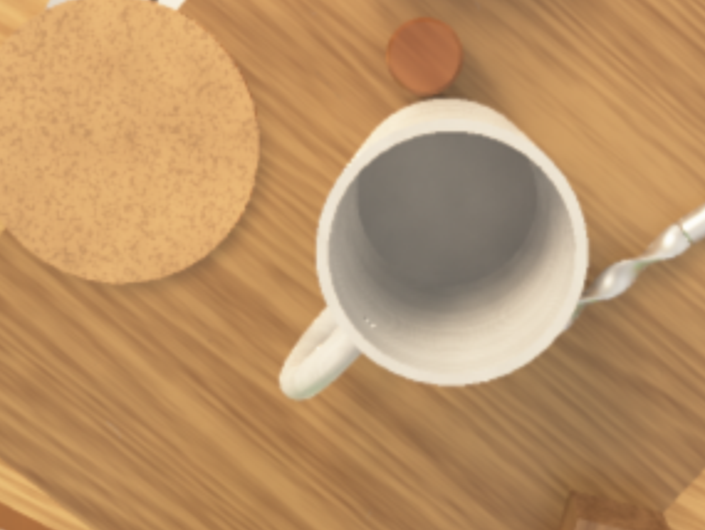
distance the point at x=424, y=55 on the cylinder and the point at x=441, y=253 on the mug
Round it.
0.08 m
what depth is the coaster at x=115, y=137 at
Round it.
0.34 m
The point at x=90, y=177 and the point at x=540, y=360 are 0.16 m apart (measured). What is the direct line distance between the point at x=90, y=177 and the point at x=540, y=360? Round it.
0.16 m
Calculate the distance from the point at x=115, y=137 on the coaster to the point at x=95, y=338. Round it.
0.07 m
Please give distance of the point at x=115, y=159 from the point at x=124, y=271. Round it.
0.04 m
